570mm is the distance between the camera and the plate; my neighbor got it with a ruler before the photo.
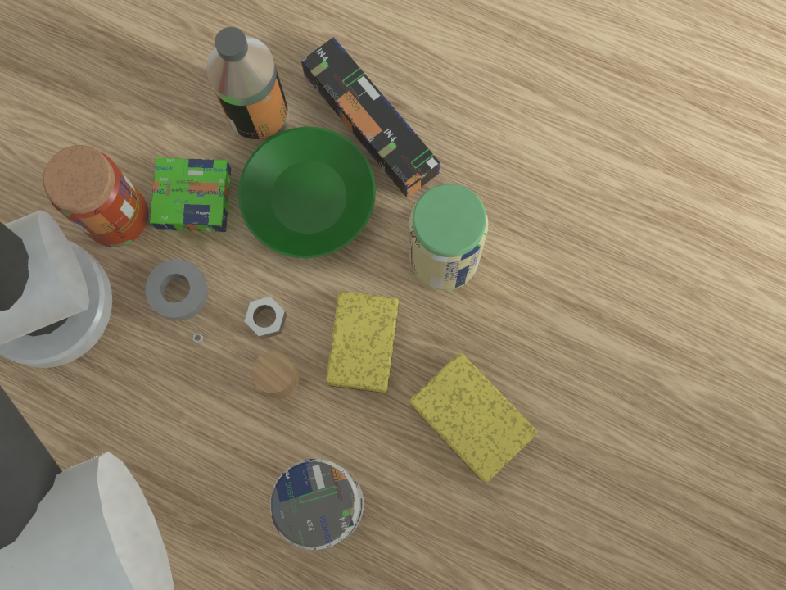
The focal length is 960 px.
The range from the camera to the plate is 570mm.
